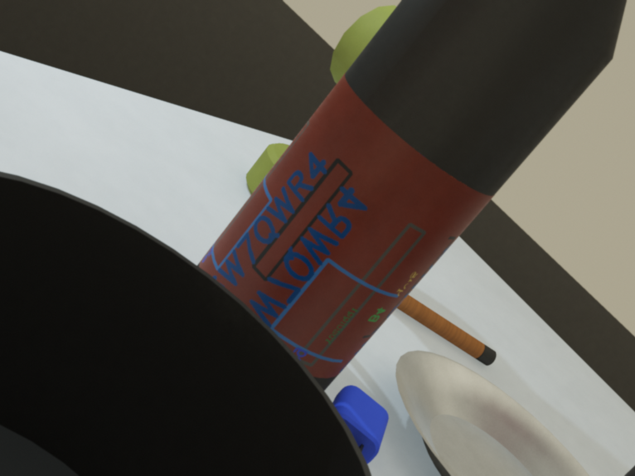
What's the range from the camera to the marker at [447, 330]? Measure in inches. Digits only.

29.9

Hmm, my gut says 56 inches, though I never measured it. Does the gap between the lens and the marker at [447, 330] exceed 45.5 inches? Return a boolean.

false

